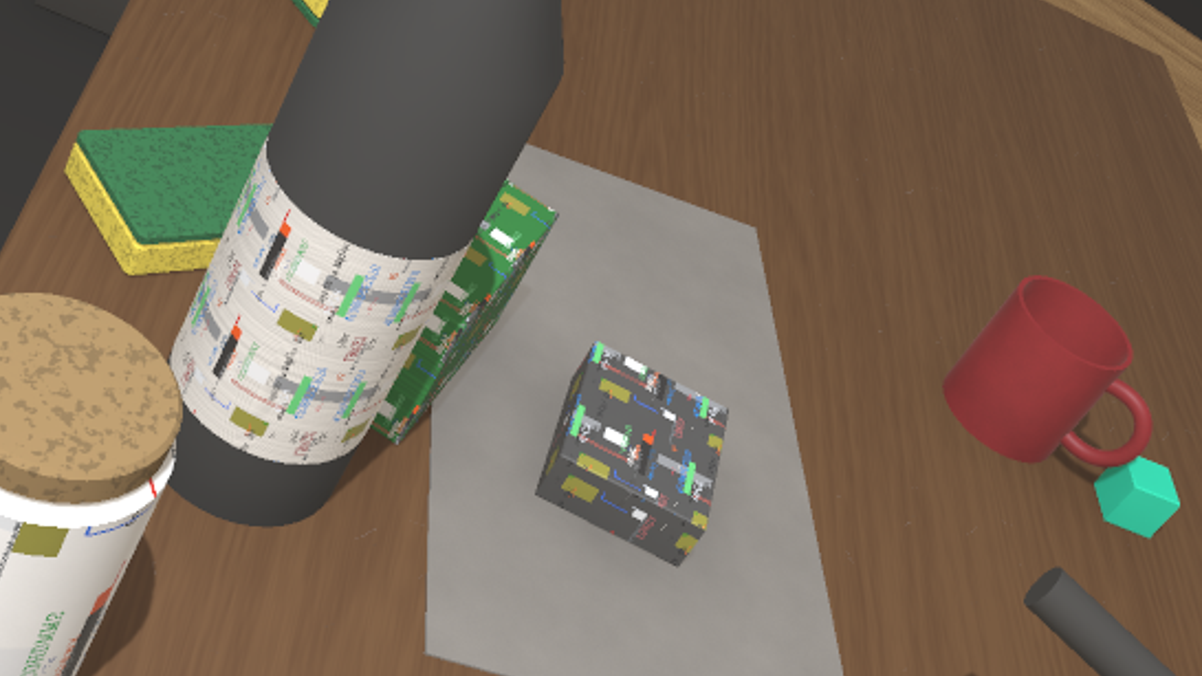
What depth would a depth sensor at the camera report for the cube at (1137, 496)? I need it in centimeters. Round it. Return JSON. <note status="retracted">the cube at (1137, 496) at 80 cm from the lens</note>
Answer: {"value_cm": 103}
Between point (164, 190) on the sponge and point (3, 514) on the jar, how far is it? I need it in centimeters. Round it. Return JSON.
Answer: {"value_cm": 32}
